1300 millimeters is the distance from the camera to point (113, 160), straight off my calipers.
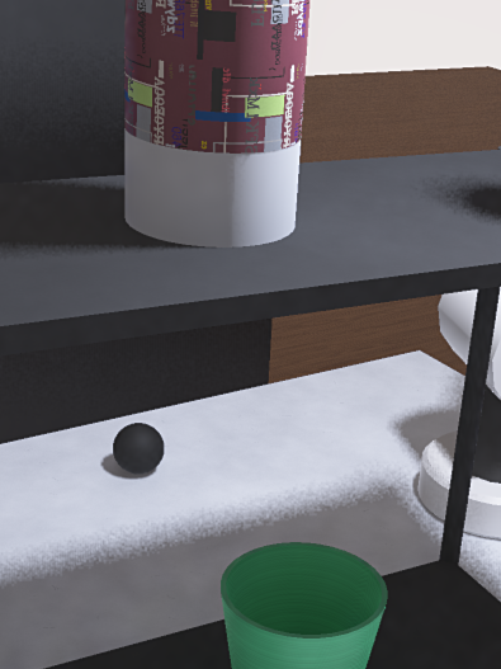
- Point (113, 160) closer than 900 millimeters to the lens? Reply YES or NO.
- NO.
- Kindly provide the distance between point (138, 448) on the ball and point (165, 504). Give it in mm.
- Approx. 51 millimeters.
